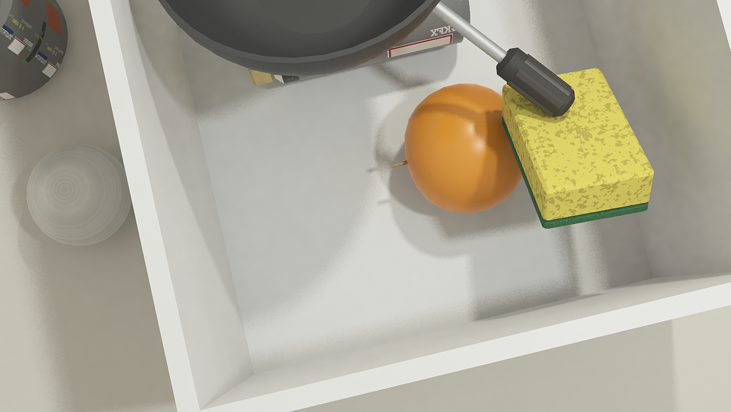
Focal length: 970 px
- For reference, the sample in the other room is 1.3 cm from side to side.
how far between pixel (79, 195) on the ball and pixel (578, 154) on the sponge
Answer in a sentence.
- I get 30.6 cm.
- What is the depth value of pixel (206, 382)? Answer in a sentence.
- That's 47.8 cm.
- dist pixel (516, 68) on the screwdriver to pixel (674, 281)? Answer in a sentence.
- It's about 15.6 cm.
